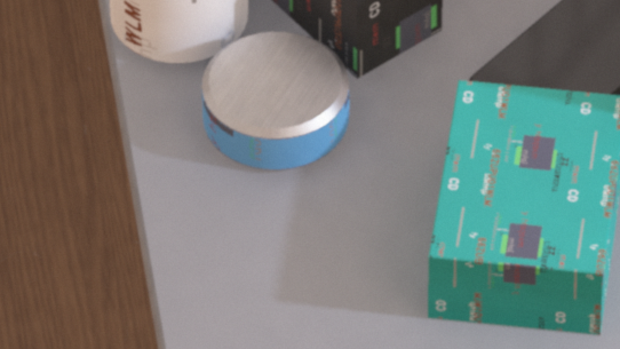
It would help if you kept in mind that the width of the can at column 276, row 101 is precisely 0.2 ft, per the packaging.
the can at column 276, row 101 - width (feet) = 0.2
